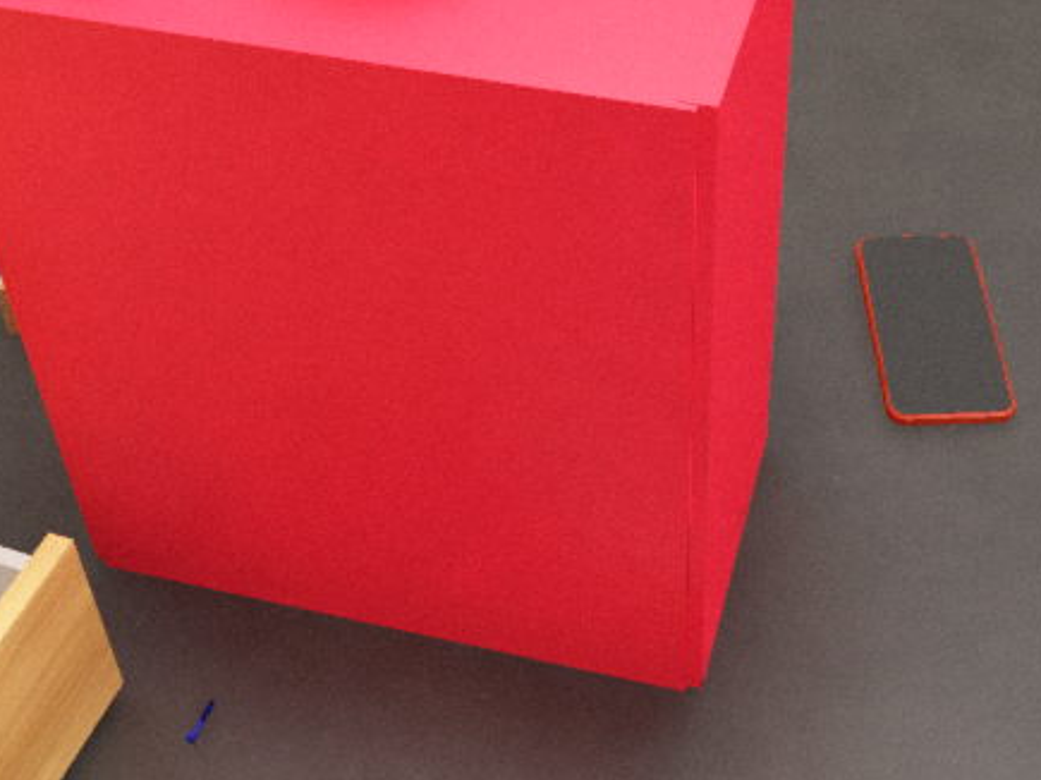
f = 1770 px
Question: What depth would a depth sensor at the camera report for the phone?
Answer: 101 cm.

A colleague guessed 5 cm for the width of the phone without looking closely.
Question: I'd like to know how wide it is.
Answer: 7 cm.

